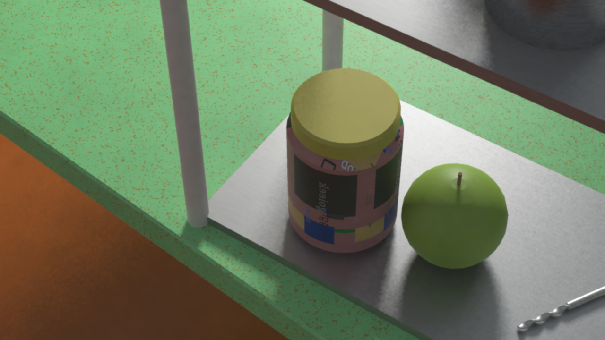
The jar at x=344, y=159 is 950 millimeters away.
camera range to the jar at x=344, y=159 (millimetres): 950
